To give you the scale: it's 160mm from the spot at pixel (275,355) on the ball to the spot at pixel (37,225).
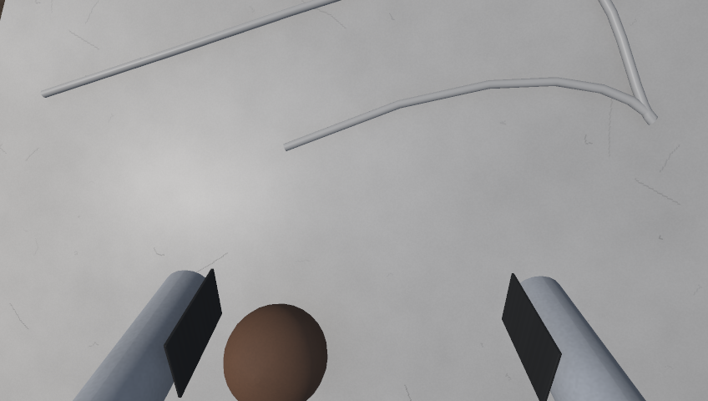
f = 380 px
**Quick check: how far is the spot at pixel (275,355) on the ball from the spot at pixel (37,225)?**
According to the information above, 160mm.

